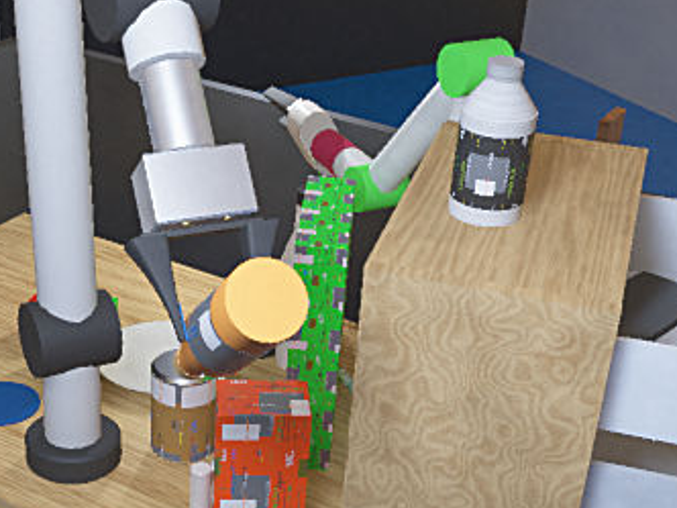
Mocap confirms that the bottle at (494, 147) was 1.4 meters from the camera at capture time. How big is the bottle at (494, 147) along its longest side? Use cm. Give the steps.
Depth ≈ 140.0 cm (your figure)
Endpoints: (481, 226), (507, 56)
Size in the image = √((507 − 481)² + (226 − 56)²) = 172 px
Focal length ≈ 1350 px
Real size = depth × size in the image / focal length = 140.0 × 172 / 1350 = 17.8 cm
